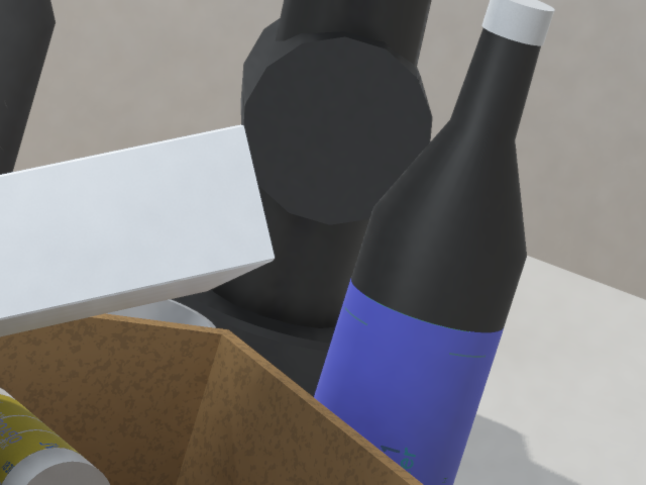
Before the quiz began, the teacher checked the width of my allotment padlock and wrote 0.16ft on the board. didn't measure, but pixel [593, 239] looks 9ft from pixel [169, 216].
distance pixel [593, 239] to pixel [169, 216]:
11ft.
